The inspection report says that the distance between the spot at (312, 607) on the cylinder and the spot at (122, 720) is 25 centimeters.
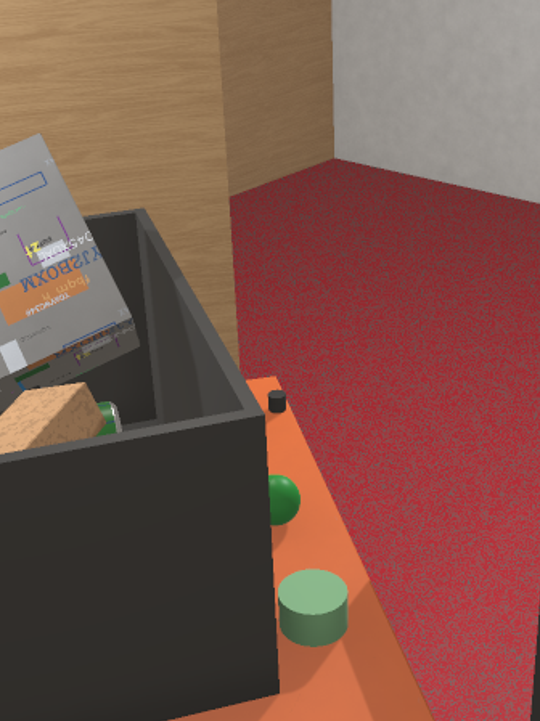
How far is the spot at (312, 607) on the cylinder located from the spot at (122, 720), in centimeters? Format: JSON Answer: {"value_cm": 25}
